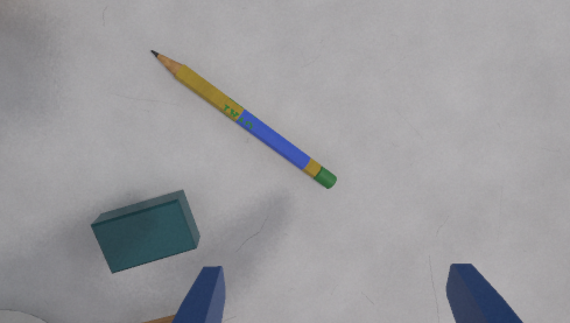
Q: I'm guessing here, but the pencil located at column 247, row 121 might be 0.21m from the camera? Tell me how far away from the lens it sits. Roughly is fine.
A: 0.23m
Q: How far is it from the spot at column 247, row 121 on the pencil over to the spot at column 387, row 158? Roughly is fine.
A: 0.08m
